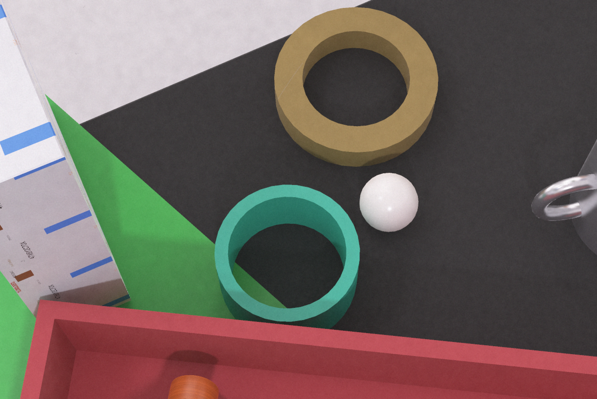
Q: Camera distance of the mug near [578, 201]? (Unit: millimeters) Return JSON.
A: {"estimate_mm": 779}
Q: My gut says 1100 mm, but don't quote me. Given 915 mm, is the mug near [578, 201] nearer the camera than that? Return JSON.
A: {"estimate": true}
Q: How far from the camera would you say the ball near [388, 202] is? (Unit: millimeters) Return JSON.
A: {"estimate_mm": 765}
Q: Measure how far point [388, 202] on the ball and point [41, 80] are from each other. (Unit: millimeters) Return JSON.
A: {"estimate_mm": 912}
